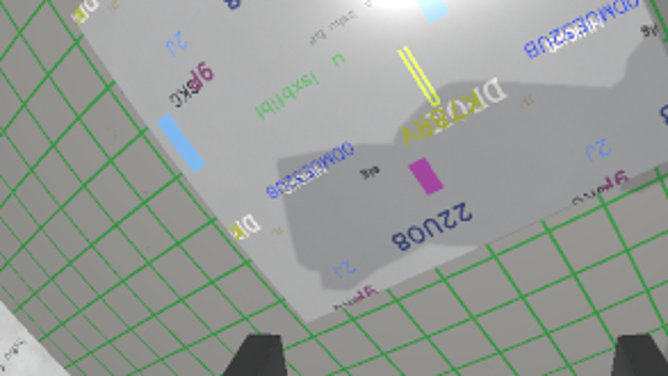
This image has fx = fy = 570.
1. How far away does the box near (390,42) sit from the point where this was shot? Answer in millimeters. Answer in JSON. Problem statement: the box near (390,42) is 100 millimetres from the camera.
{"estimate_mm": 100}
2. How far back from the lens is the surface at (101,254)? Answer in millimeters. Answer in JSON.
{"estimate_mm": 218}
